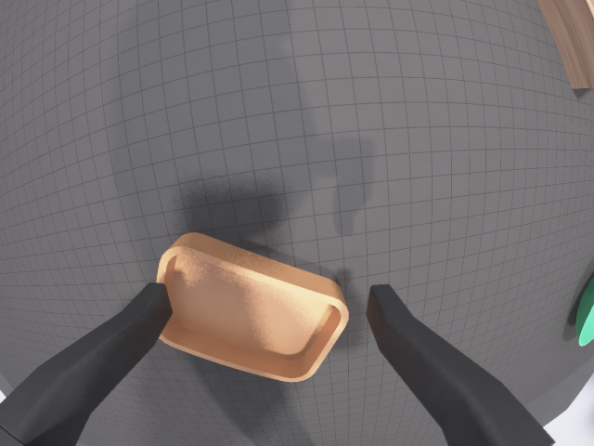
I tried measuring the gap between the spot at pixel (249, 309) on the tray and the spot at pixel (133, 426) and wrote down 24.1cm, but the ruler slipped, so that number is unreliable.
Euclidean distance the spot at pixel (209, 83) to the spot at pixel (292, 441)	30.1cm
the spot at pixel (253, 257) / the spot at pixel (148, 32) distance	13.4cm
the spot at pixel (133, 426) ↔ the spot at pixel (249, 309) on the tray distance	24.3cm
